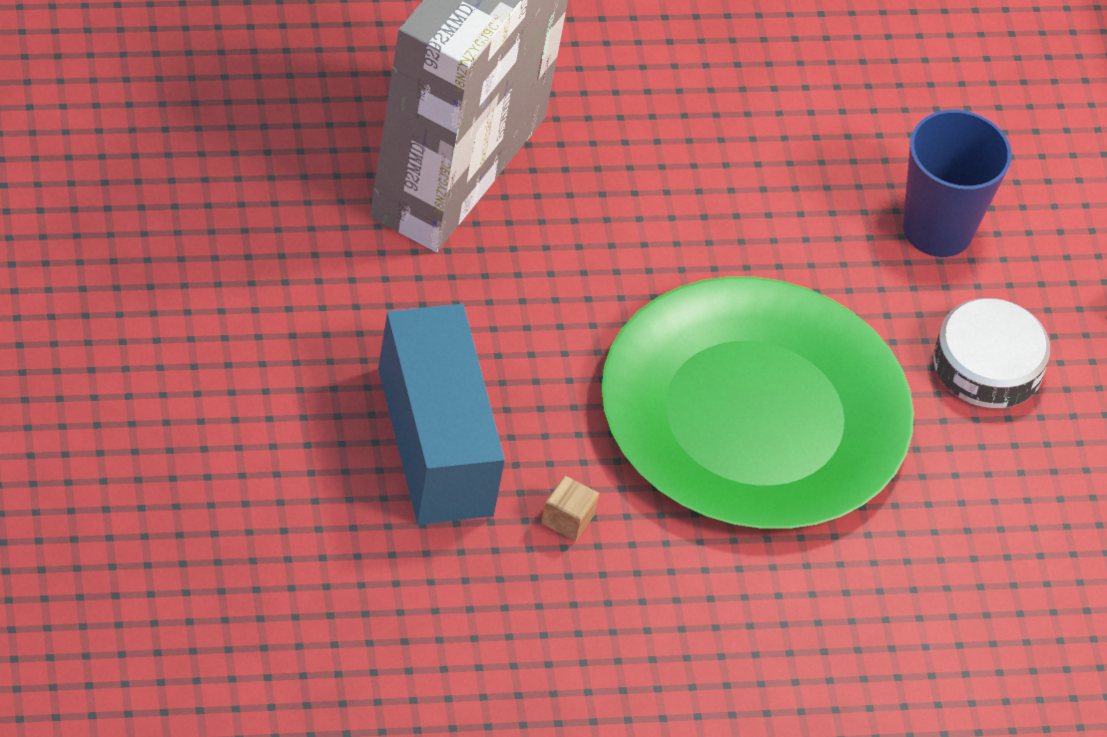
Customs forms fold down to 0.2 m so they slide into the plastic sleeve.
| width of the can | 0.08 m |
